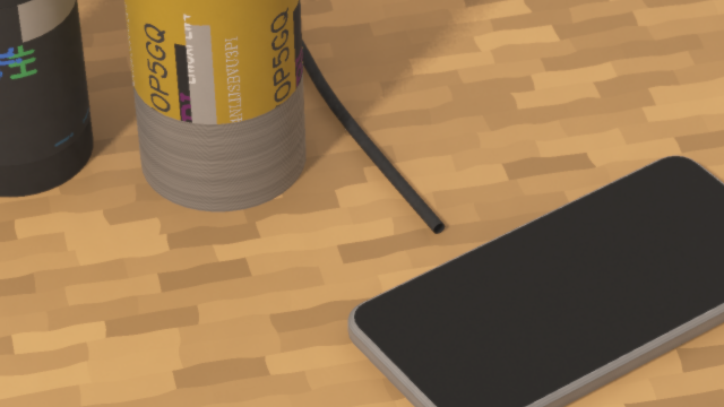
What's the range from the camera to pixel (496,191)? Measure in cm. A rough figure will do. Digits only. 79
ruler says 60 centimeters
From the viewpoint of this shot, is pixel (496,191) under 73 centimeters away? Yes
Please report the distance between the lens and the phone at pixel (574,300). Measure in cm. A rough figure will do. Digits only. 56
